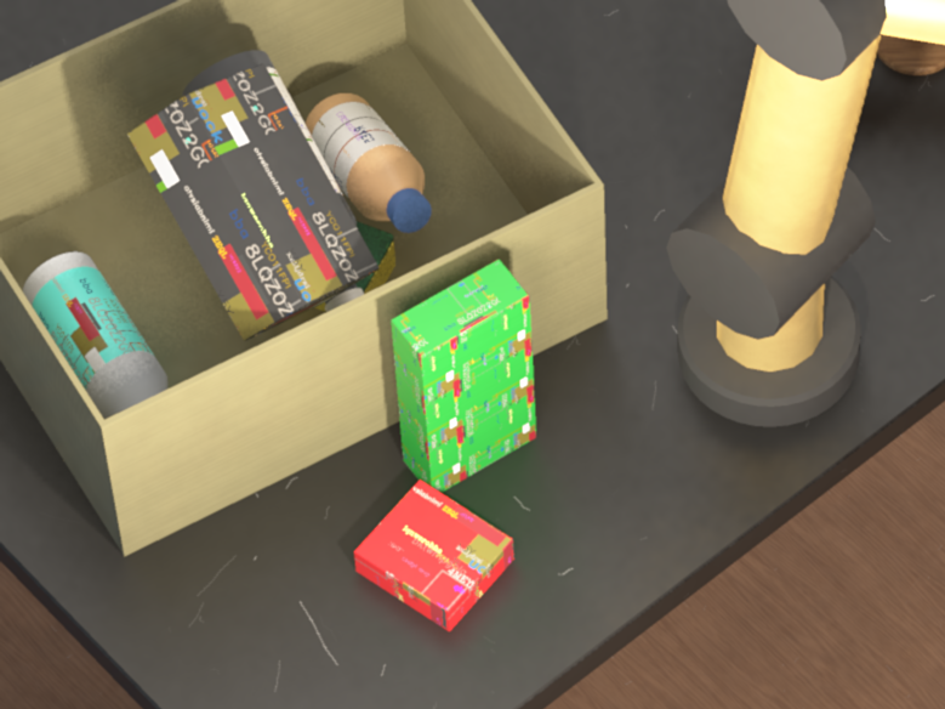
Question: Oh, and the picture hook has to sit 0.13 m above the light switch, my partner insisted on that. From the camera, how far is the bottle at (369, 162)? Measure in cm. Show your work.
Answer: Actual size ≈ 5.4 cm
Endpoints: (342, 188), (399, 141)
Size in pixels = √((399 - 342)² + (188 - 141)²) = 74 px
Focal length ≈ 5130 px
Distance = focal length × actual size / size in pixels = 5130 × 5.4 / 74 = 374.4 cm
